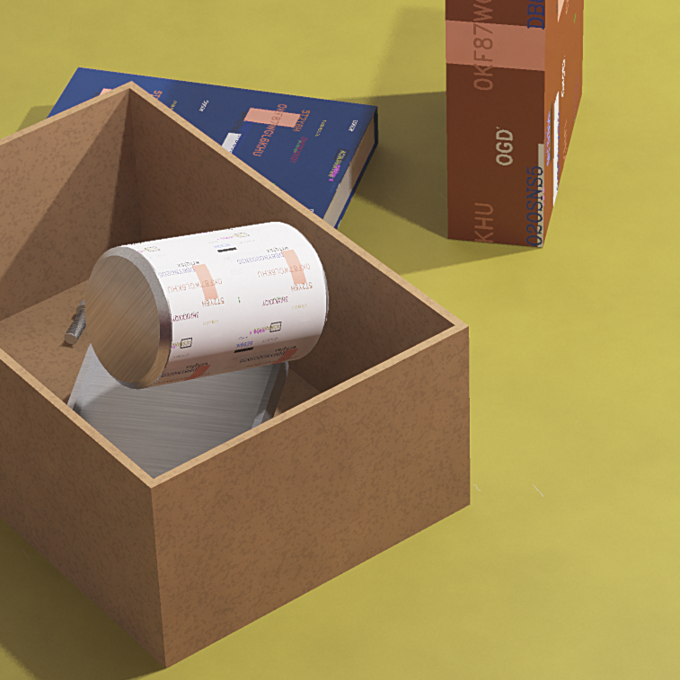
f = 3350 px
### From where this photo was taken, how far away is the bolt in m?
about 1.91 m

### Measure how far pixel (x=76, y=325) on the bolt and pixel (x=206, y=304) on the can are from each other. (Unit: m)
about 0.22 m

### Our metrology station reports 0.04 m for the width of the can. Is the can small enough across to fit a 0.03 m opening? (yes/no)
no

